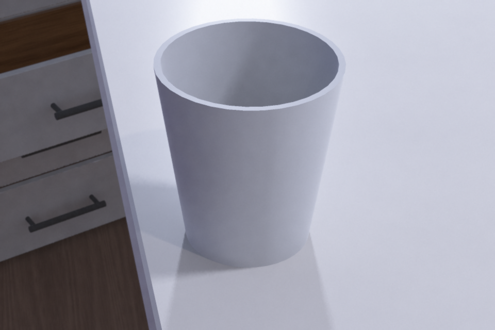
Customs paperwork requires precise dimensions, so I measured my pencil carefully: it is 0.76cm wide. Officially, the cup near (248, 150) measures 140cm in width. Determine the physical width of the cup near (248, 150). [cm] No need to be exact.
It looks closer to 7cm, so I'd double-check that 140cm.
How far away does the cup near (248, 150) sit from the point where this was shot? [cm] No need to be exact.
50cm
